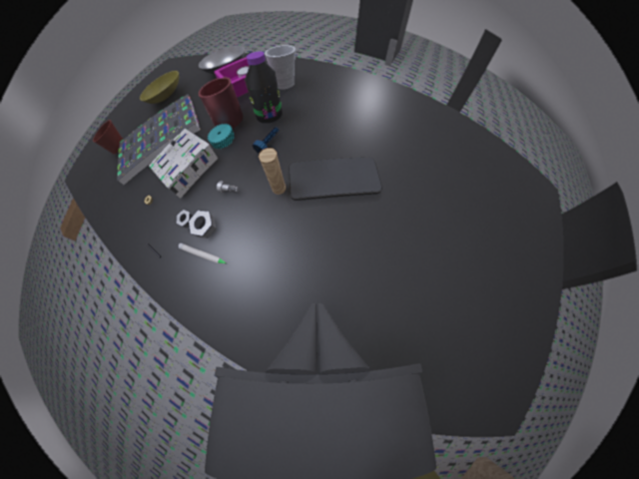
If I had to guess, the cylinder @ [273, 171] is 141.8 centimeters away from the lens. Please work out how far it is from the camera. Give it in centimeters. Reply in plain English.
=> 27.9 centimeters or so.
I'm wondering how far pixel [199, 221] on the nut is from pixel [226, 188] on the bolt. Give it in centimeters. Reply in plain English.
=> About 7.2 centimeters.
